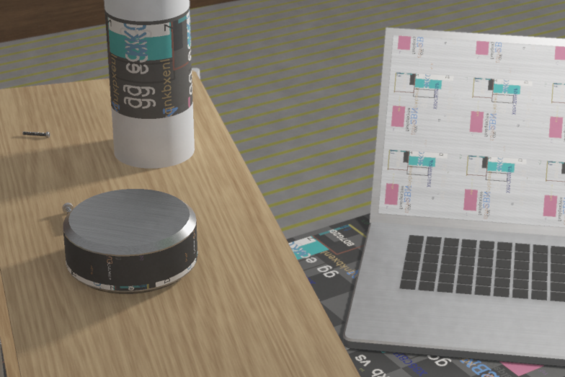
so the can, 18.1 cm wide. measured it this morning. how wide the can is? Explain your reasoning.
Real span ~ 18.1 cm (given)
There's nothing to calculate: the width is 18.1 cm.
